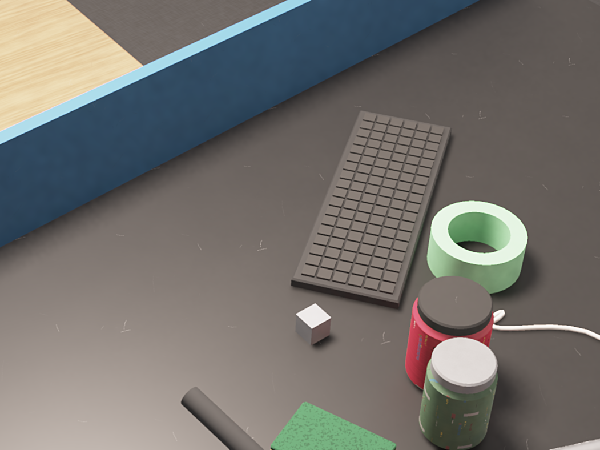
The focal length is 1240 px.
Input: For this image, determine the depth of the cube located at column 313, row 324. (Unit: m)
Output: 1.39
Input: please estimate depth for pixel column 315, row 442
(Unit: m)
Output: 1.25
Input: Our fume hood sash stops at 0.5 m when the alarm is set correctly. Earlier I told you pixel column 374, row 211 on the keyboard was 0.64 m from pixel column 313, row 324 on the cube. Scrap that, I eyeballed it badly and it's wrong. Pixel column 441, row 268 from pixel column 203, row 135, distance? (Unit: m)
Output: 0.39
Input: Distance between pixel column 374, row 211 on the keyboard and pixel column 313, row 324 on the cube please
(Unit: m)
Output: 0.23
